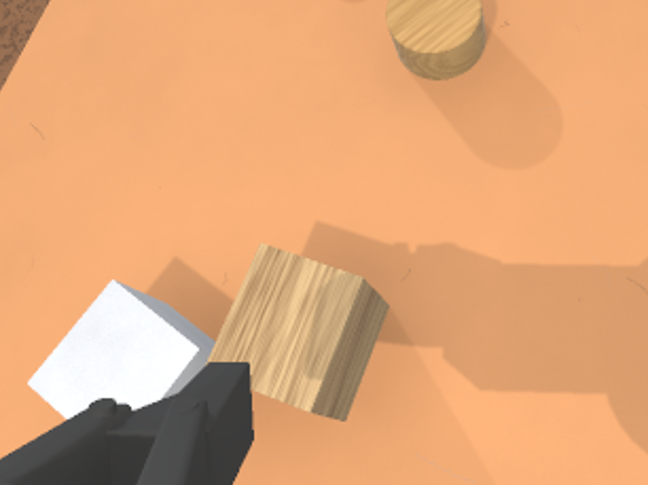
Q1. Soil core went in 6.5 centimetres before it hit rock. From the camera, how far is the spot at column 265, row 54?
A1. 35.6 centimetres.

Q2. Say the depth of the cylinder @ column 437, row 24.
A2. The depth is 31 centimetres.

